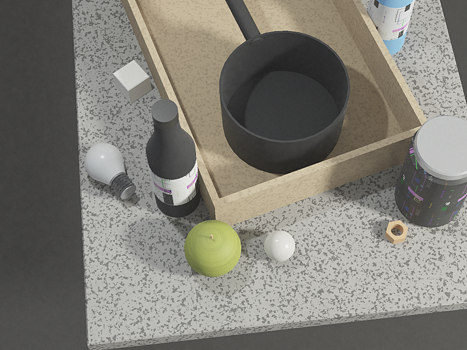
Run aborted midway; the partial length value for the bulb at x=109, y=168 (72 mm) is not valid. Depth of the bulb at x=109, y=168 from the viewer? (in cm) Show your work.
Real span: about 7.4 cm
Edge pixels: (88, 151), (133, 183)
Apparent span = sqrt((133 - 88)^2 + (183 - 151)^2) = 55 px
Focal length: about 940 px
Distance from the camera = focal length * real span / apparent span = 940 * 7.4 / 55 = 126.5 cm
